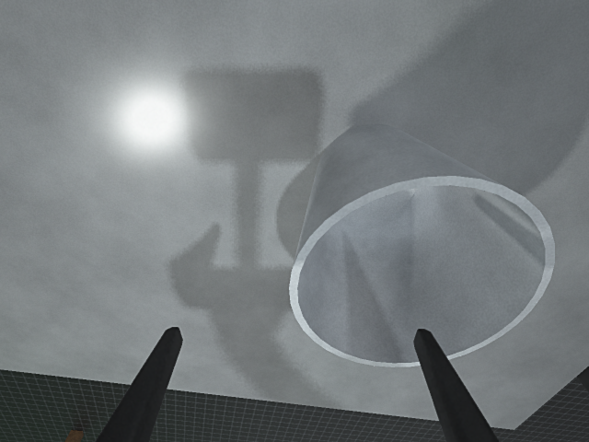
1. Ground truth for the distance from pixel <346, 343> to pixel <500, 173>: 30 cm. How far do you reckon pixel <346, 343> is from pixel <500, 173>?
30 cm
